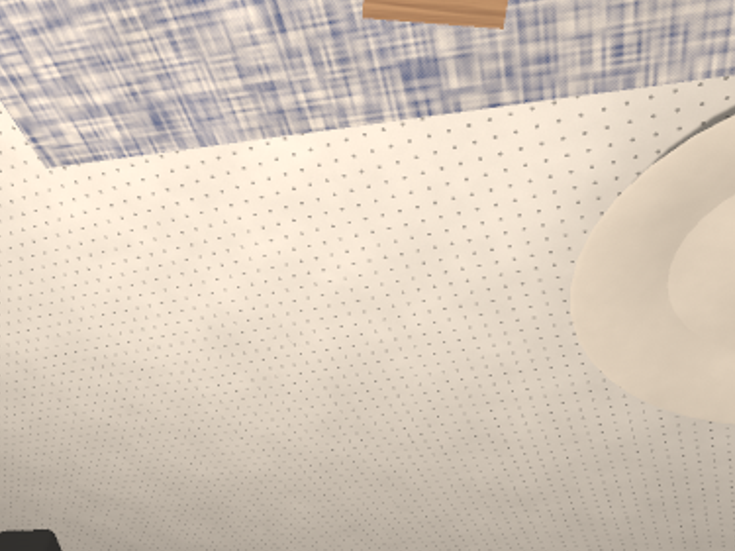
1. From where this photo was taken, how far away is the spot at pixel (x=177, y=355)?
55.7cm
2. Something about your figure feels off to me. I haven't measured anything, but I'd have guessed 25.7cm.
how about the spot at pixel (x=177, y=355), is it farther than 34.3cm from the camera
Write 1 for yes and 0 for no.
1
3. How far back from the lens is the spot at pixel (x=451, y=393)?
54.2cm
